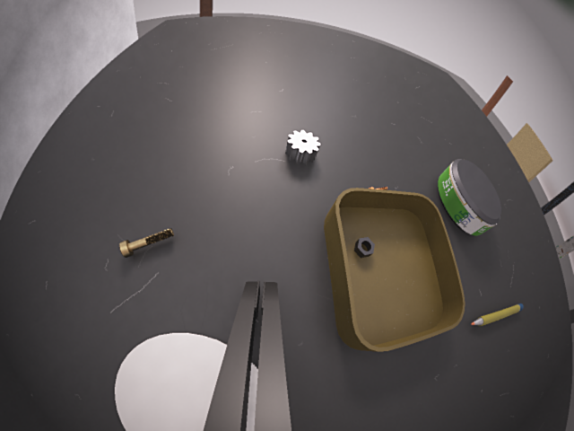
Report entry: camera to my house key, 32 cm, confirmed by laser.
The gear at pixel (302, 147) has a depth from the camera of 18 cm.
